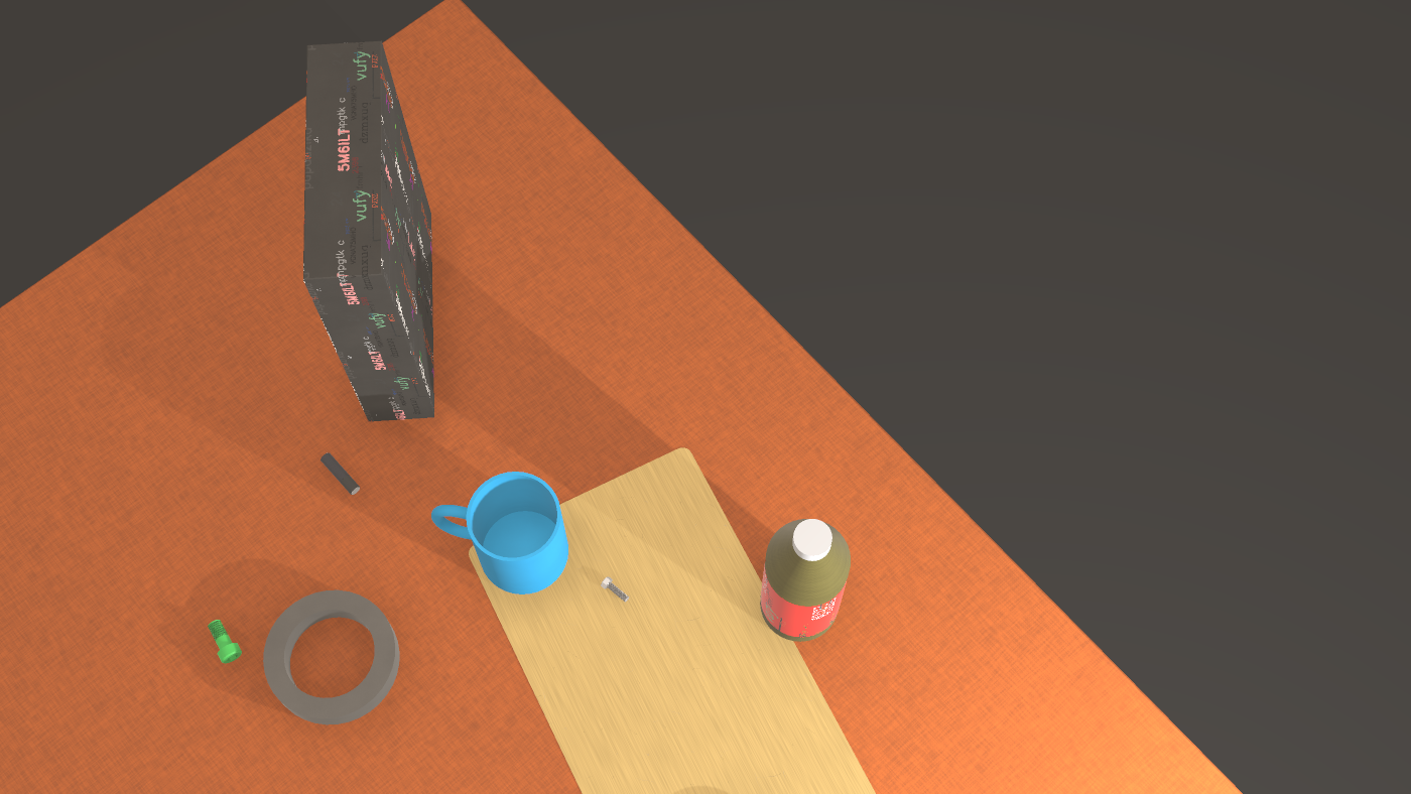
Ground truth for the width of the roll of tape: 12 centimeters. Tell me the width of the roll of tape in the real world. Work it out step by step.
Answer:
Real size ≈ 12.0 cm, as given
So the width is 12.0 cm.
